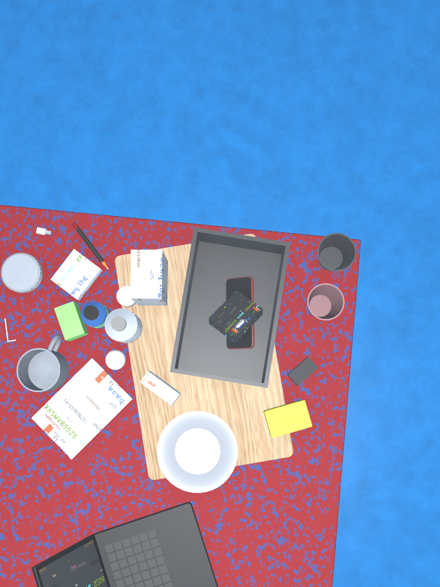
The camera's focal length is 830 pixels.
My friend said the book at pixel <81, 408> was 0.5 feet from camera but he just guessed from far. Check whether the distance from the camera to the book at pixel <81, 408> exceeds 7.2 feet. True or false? false
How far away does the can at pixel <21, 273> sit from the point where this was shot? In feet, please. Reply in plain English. The camera is separated from the can at pixel <21, 273> by 5.9 feet.
